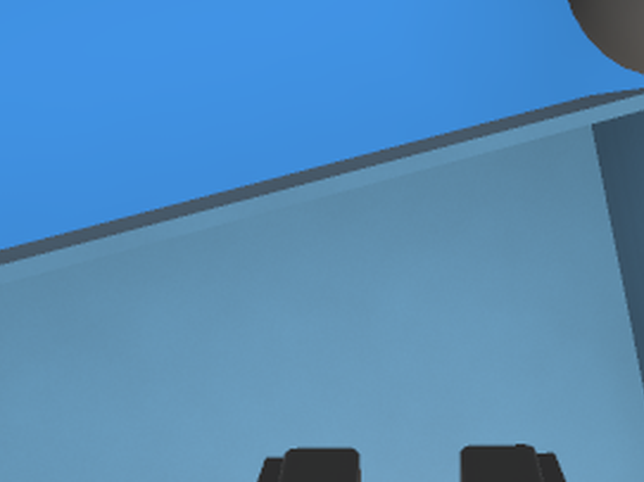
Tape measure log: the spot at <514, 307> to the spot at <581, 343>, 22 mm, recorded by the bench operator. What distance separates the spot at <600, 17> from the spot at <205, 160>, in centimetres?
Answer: 9.5
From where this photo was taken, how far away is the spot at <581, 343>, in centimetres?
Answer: 22.7
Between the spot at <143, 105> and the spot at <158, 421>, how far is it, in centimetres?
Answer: 7.3
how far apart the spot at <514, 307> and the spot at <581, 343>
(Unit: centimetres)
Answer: 2.2
